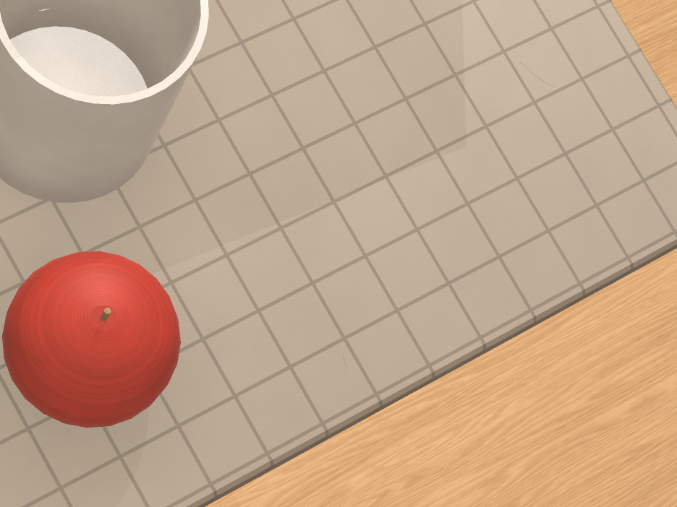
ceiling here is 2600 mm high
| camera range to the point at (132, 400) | 739 mm |
